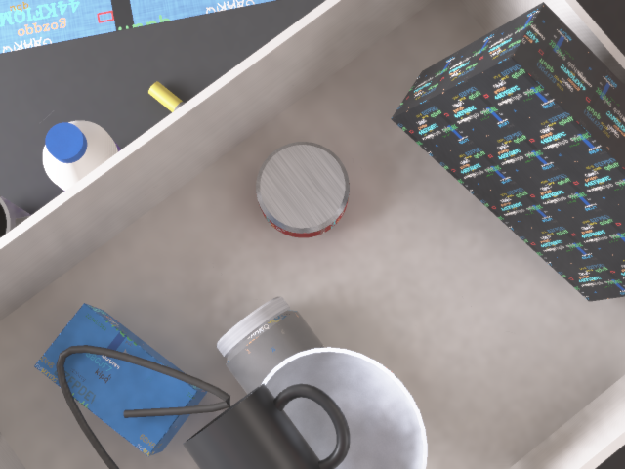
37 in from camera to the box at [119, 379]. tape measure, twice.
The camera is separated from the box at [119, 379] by 37 in.
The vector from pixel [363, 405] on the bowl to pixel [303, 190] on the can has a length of 9.9 in.
